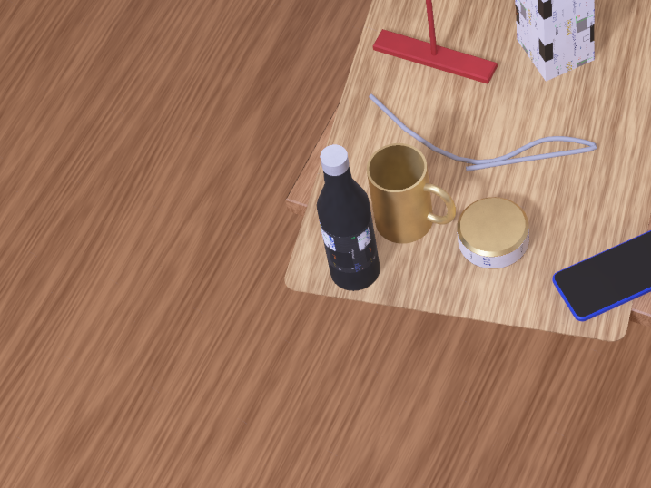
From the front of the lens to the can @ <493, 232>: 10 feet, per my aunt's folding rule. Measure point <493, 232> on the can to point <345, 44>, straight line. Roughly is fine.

5 feet

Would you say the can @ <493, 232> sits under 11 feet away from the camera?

Yes

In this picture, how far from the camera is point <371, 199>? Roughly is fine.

10 feet

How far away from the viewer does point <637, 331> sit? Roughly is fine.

13 feet

